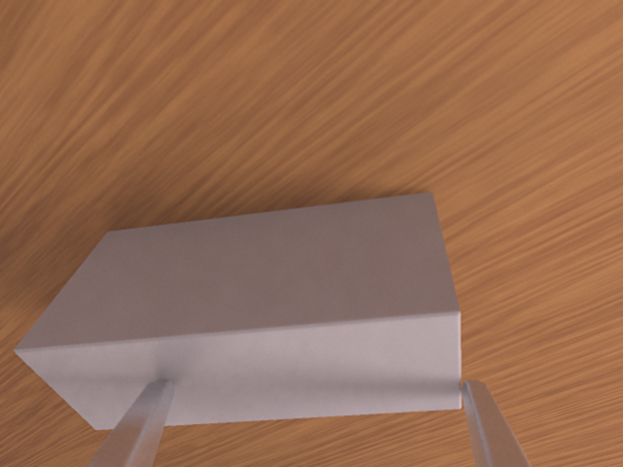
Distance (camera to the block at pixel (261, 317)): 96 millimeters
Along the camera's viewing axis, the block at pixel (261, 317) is 96 millimeters out.
